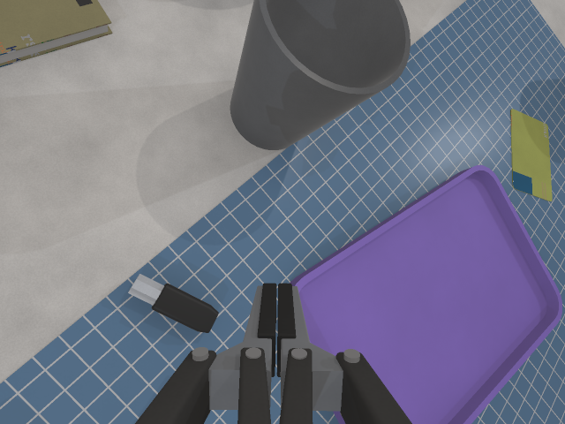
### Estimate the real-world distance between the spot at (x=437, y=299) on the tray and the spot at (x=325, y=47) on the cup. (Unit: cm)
Around 19.9cm.

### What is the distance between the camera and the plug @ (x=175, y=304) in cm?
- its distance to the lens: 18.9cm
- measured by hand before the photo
The answer is 18.9cm.

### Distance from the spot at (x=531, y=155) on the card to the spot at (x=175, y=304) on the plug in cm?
34.6cm

